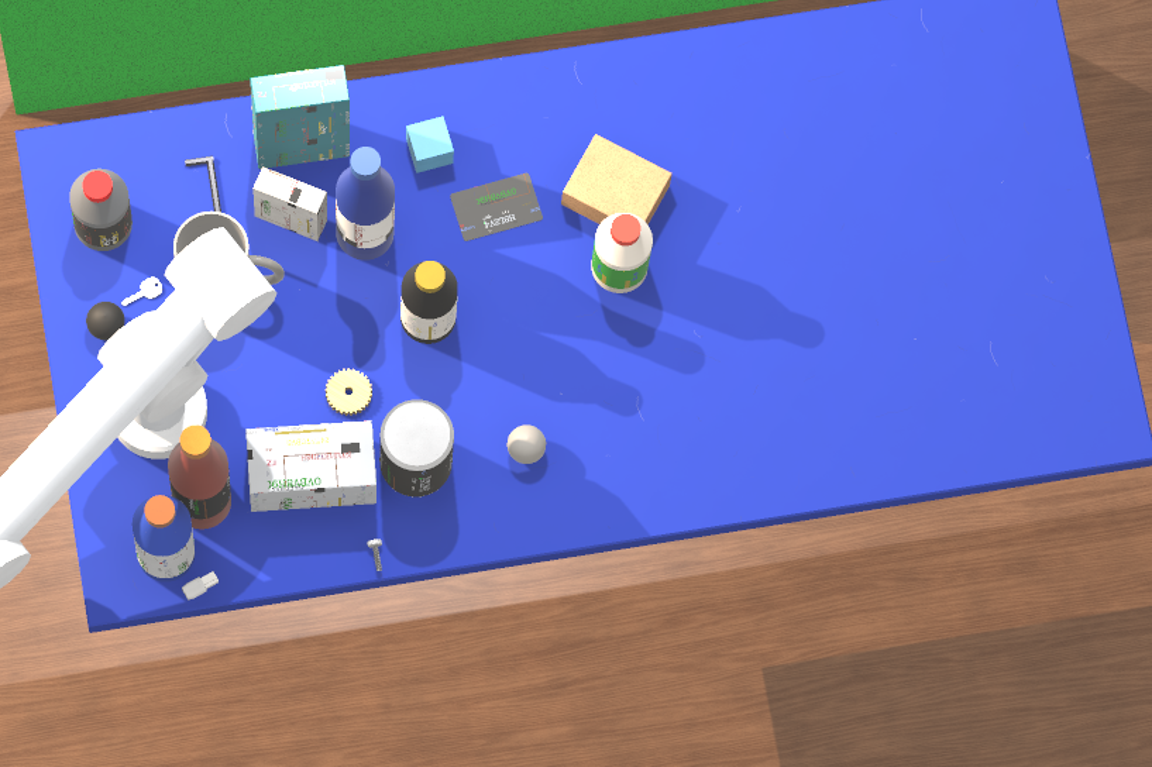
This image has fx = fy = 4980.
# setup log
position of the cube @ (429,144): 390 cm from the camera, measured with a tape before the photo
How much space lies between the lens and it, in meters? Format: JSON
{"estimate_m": 3.9}
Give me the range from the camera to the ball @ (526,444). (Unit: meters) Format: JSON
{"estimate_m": 3.83}
